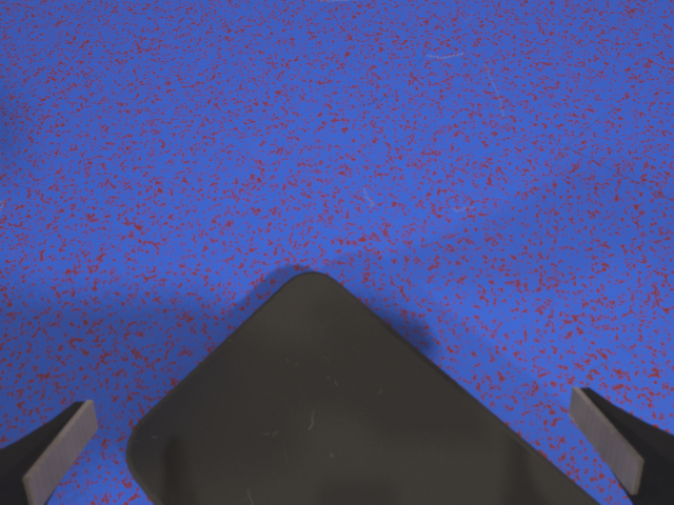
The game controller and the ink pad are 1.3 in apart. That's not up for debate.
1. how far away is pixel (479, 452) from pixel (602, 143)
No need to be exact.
Somewhere around 4 in.
